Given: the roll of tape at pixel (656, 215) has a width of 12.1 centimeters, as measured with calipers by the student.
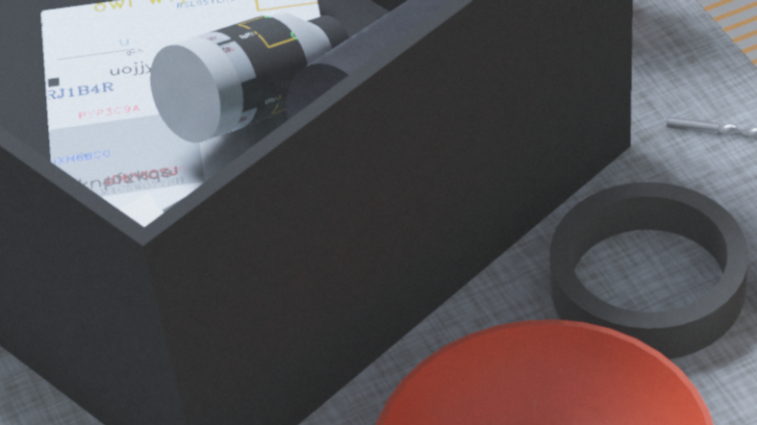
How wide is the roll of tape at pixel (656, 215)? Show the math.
Real size = 12.1 cm, as given
So the width is 12.1 cm.
